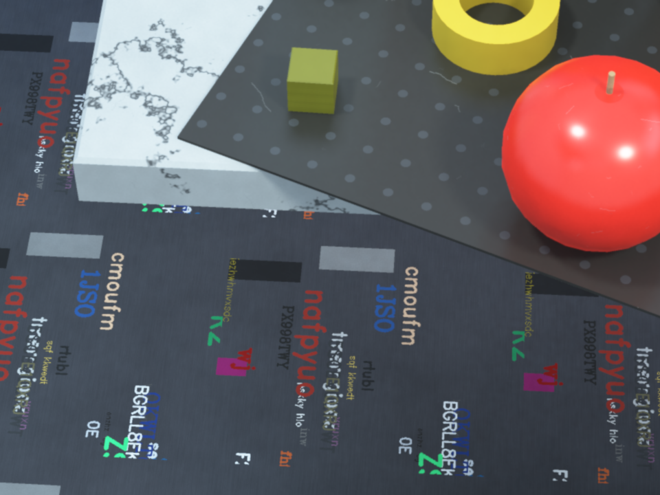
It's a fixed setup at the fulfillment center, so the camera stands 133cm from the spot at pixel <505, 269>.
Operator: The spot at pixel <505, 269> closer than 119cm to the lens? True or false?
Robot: false
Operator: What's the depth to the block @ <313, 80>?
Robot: ~68.7cm
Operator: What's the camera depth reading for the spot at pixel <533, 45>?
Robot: ~70.2cm
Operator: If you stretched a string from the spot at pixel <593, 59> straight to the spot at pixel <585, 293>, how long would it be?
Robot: ~68.6cm
